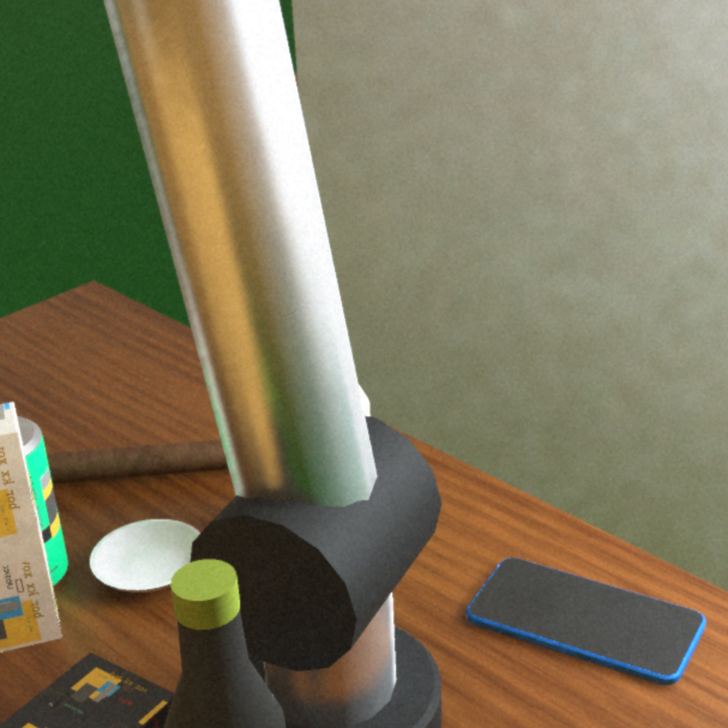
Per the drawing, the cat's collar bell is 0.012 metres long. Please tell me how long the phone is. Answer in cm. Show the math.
Depth ≈ 91.9 cm
Opposite edges: (483, 585), (692, 652)
Size in pixels = √((692 - 483)² + (652 - 585)²) = 219 px
Focal length ≈ 1330 px
True size = depth × size in pixels / focal length = 91.9 × 219 / 1330 = 15.1 cm
